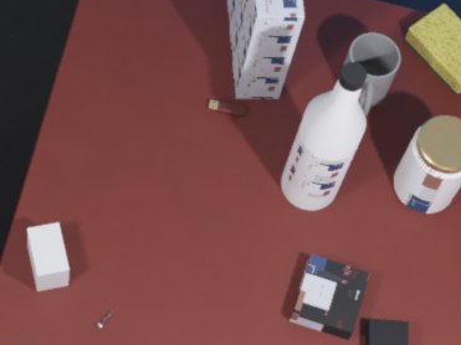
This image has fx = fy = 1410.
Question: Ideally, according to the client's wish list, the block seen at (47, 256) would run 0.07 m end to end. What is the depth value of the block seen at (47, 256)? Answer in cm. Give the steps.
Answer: Actual size ≈ 7.6 cm
Opposite edges: (41, 226), (54, 287)
Apparent size = √((54 - 41)² + (287 - 226)²) = 62 px
Depth = focal length · actual size / apparent size = 1410 · 7.6 / 62 = 172.8 cm
